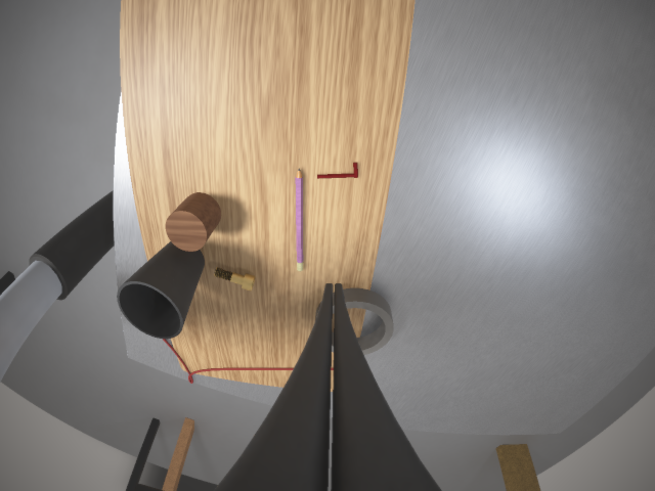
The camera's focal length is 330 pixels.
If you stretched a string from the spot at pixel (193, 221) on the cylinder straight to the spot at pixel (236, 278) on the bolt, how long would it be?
The distance is about 9.7 centimeters.
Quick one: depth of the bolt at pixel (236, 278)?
Estimated at 36.1 centimeters.
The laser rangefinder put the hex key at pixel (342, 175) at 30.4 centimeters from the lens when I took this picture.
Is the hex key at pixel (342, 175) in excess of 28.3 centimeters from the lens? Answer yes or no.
yes
